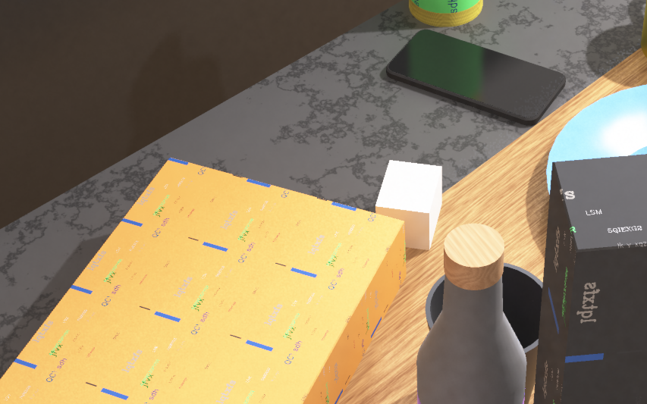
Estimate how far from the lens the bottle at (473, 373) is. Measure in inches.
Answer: 27.2 inches
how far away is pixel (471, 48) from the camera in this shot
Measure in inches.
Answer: 44.4 inches
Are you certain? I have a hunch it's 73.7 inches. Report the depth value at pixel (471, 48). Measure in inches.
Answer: 44.4 inches
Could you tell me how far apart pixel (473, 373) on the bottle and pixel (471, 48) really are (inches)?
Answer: 19.4 inches
